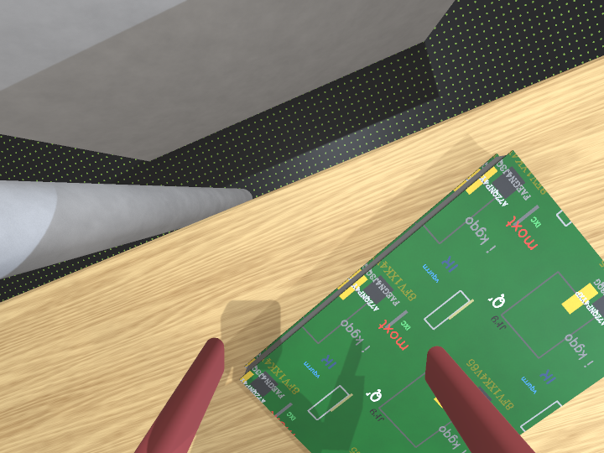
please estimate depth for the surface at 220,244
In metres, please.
0.21 metres
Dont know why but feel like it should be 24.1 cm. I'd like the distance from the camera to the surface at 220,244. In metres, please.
0.21 metres
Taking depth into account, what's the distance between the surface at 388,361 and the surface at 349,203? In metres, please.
0.119 metres
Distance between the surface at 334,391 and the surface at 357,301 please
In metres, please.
0.072 metres
